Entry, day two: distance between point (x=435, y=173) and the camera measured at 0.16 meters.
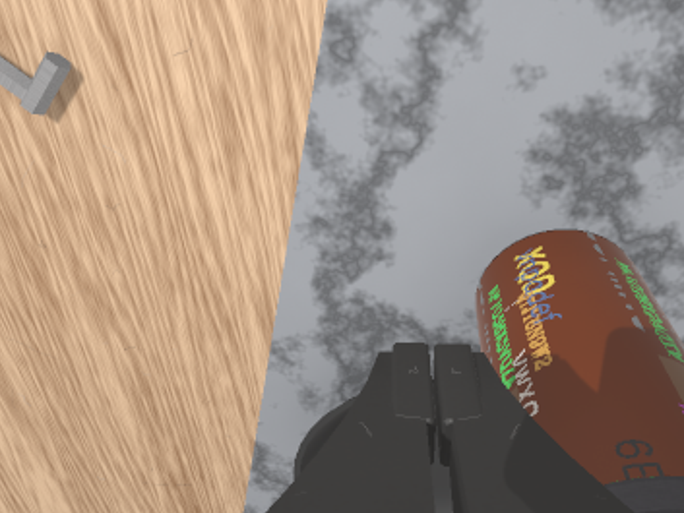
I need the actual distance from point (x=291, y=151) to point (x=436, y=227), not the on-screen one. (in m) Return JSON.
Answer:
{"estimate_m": 0.048}
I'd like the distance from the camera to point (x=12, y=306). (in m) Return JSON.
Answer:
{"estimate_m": 0.208}
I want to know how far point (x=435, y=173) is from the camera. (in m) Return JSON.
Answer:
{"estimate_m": 0.16}
